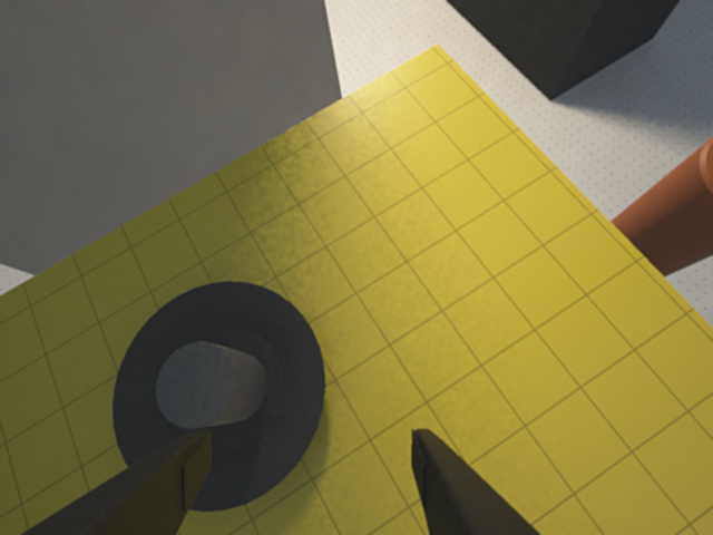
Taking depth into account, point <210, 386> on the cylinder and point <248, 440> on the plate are 77 millimetres apart.
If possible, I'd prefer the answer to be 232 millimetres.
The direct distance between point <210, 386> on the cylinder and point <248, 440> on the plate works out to 77 millimetres.
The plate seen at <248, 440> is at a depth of 310 millimetres.
